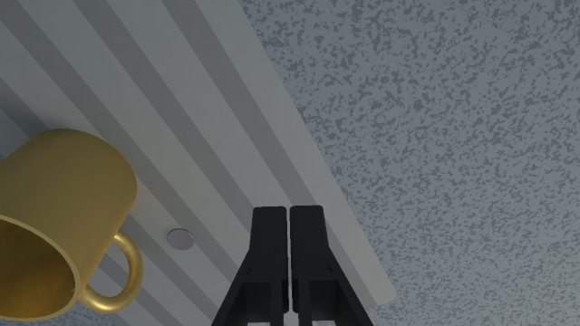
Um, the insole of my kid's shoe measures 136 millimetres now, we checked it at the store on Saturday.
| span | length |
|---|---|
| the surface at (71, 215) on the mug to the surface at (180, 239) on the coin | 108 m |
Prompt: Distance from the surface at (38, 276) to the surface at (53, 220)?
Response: 78 millimetres

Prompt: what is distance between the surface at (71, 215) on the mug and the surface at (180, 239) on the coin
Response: 108 m can't be right. It looks like about 108 millimetres.

